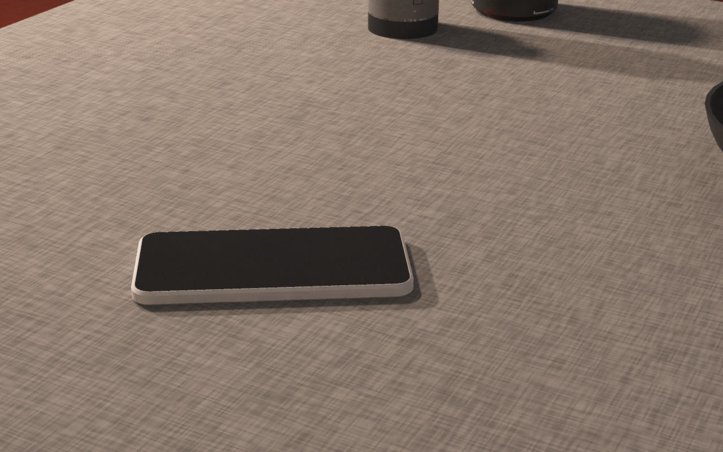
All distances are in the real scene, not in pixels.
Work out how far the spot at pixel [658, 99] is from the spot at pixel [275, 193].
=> 32 cm.
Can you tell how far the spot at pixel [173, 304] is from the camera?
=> 63.5 cm.
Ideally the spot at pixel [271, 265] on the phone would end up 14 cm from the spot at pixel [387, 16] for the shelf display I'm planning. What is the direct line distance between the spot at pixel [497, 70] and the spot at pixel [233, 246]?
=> 36.1 cm.
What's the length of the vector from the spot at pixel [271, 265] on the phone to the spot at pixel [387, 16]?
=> 42.4 cm.
